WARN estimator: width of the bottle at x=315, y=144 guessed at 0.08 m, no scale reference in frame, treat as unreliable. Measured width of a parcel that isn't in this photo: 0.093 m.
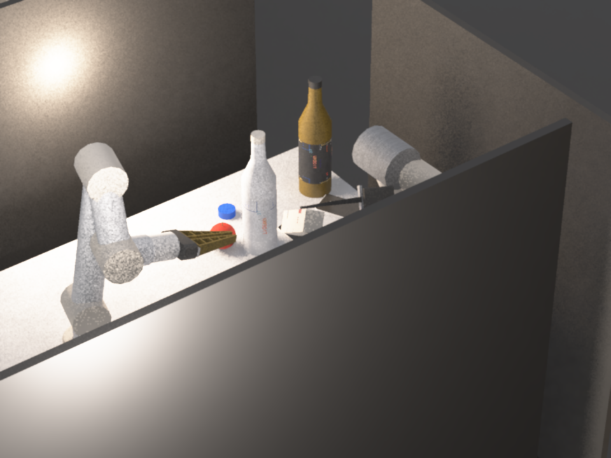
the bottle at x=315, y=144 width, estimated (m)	0.07
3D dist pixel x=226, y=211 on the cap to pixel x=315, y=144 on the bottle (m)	0.25
